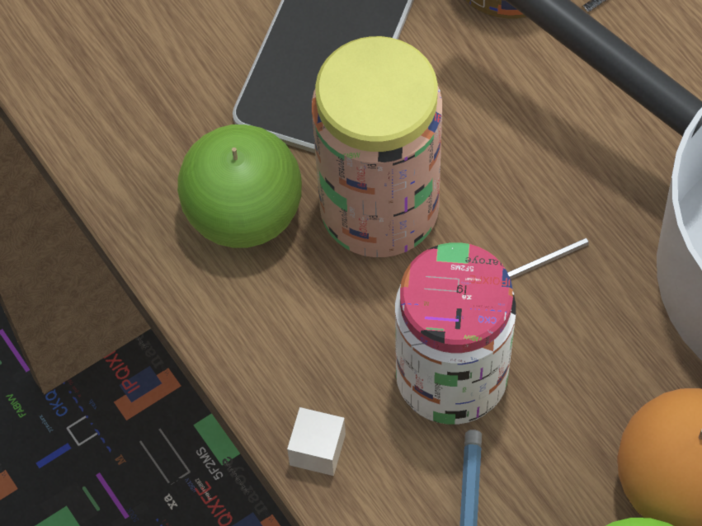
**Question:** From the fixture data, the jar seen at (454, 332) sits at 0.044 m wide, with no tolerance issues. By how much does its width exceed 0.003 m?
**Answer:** 0.041 m

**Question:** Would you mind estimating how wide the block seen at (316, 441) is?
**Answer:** approximately 0.02 m

